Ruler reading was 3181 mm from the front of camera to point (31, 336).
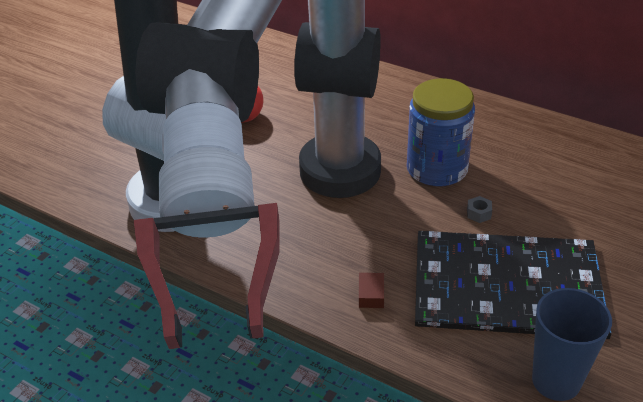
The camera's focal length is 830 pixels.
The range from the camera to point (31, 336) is 3181 mm.
